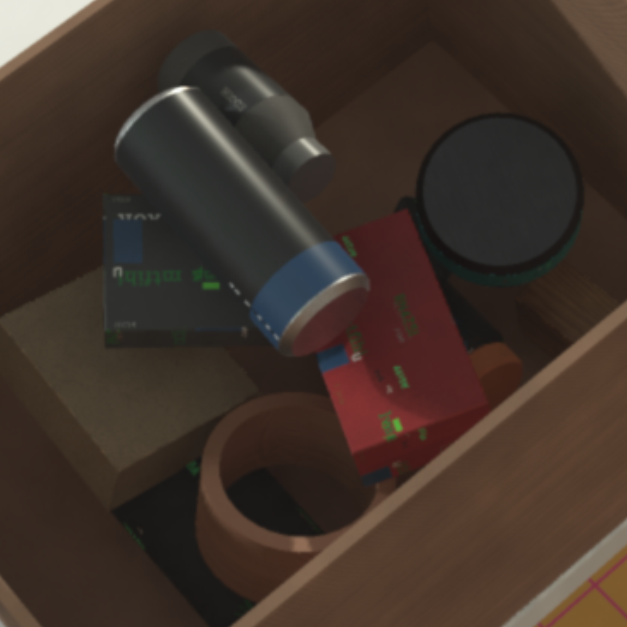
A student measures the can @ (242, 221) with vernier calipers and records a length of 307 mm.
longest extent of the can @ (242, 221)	307 mm
